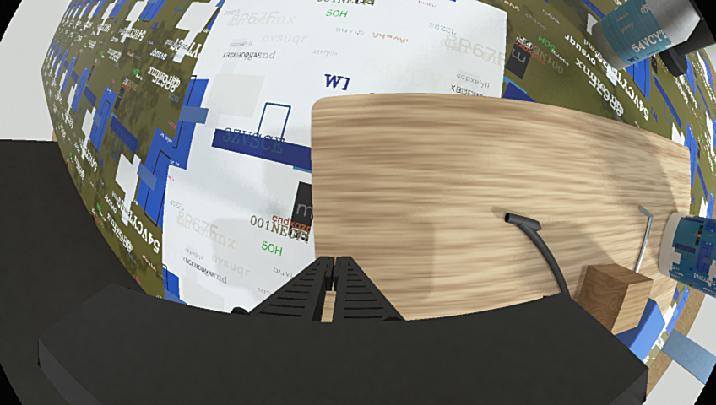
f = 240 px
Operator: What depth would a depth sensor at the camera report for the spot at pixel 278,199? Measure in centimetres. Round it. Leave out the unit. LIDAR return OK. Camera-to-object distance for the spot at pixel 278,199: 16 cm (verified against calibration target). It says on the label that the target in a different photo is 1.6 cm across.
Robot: 16
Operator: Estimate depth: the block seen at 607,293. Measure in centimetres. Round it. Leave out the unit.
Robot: 11
